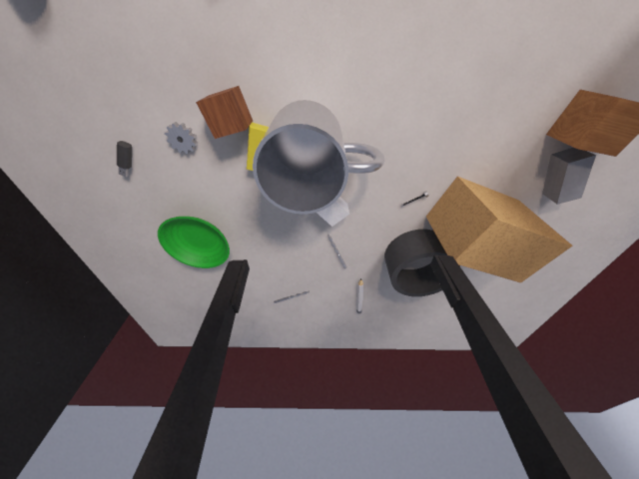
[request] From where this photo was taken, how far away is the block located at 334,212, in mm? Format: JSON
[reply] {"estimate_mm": 296}
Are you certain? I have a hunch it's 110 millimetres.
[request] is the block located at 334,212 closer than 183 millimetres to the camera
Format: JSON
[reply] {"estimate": false}
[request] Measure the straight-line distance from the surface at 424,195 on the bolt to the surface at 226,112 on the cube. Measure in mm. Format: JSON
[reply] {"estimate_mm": 237}
